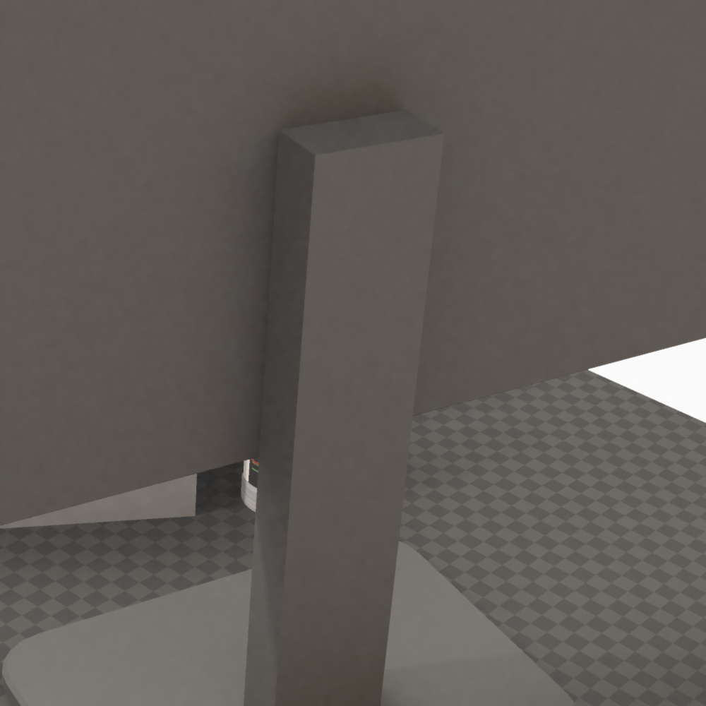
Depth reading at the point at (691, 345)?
95.1 inches.
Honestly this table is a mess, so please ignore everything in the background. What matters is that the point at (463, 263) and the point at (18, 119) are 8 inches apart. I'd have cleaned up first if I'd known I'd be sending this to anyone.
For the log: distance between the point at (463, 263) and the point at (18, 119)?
8 inches.
